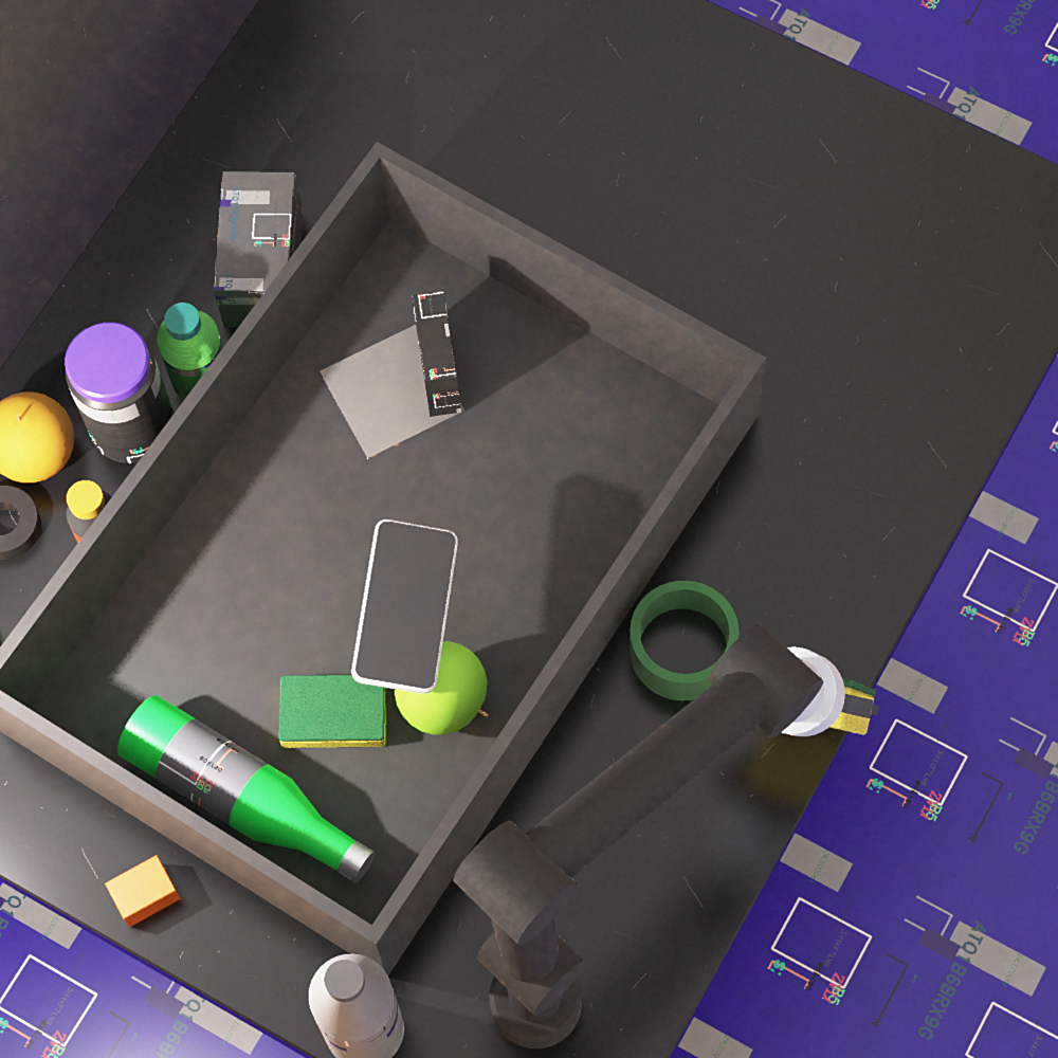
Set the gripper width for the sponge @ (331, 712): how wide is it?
0.06 metres
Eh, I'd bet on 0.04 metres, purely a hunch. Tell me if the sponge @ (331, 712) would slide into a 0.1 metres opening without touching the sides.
yes
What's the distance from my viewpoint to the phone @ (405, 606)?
2.24 metres
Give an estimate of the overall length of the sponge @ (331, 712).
0.09 metres
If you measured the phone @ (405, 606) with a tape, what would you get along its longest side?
0.15 metres
